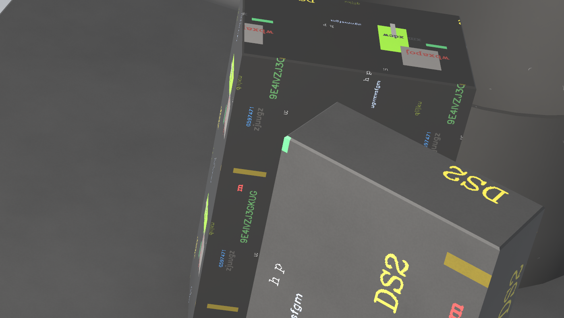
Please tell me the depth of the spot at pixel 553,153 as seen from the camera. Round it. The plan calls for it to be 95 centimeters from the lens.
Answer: 80 centimeters
